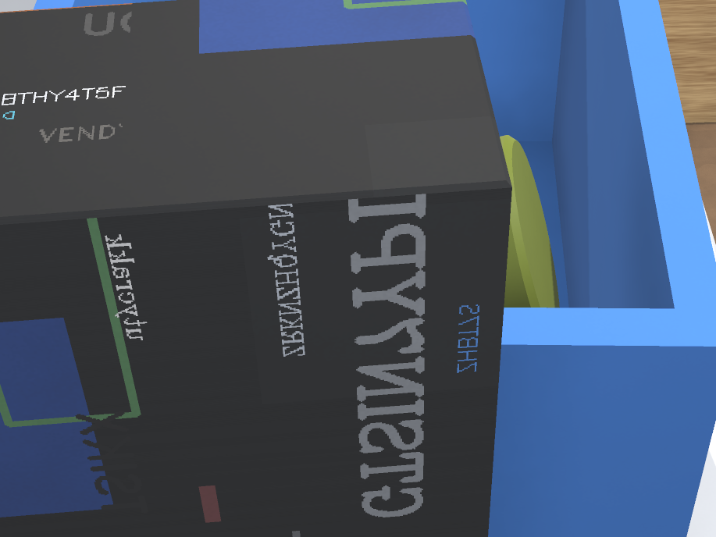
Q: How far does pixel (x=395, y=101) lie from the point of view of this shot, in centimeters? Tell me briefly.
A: Its depth is about 21cm.
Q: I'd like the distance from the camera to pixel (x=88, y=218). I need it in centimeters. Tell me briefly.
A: 19cm or so.
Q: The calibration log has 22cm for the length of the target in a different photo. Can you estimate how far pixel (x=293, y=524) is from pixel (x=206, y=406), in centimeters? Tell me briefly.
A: It's about 4cm.
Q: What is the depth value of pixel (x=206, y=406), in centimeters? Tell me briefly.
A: Estimated at 22cm.
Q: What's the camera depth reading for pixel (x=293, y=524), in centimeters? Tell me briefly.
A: 25cm or so.
